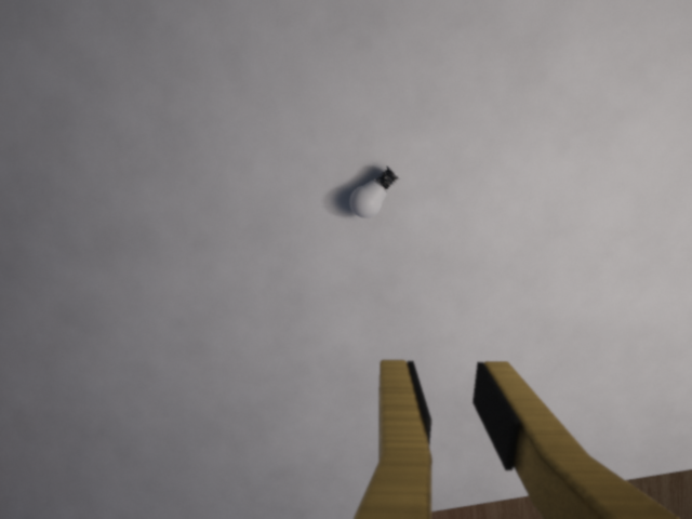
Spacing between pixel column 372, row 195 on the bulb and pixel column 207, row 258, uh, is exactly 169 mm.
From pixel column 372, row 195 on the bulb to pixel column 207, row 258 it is 169 mm.
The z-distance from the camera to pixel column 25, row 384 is 417 mm.
